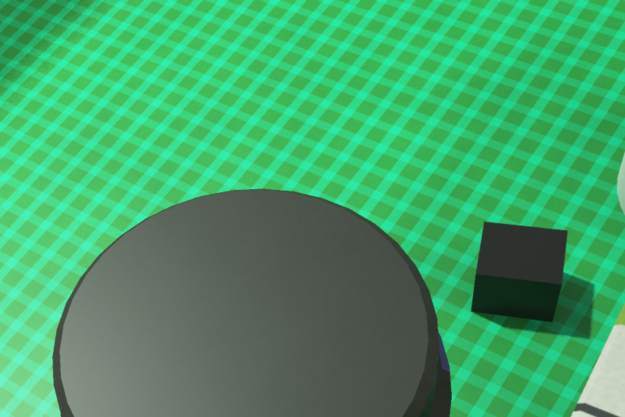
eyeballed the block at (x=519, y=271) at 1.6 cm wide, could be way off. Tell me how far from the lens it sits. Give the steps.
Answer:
True size ~ 2.5 cm
Opposite edges: (477, 265), (562, 276)
Size in the image = sqrt((562 - 477)**2 + (276 - 265)**2) = 86 px
Focal length ~ 1040 px
Depth = focal length * true size / size in the image = 1040 * 2.5 / 86 = 30.2 cm
